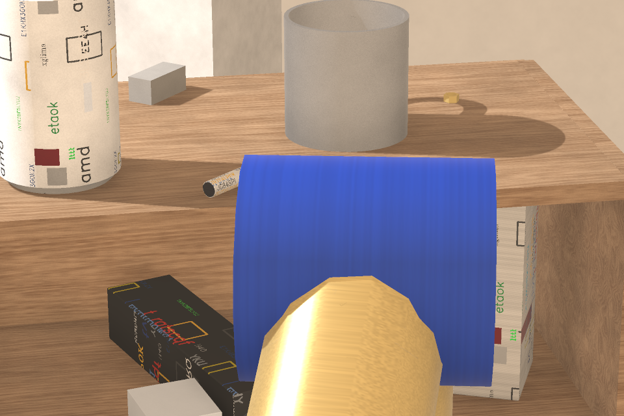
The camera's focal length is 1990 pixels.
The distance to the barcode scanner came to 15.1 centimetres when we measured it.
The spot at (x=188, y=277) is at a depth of 150.1 centimetres.
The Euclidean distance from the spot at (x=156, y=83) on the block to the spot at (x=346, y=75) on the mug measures 17.3 centimetres.
